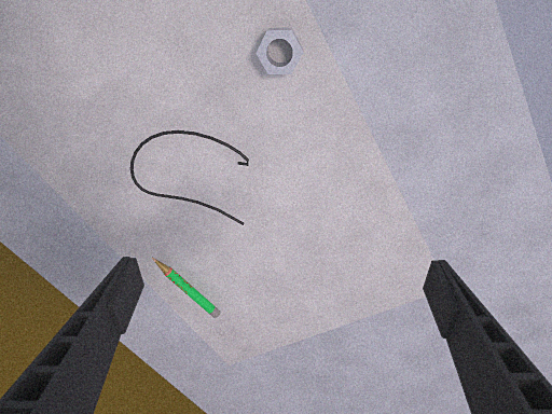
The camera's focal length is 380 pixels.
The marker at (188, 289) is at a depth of 53 centimetres.
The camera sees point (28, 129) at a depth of 43 centimetres.
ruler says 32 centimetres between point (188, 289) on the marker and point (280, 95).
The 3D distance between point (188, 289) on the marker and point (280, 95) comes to 32 centimetres.
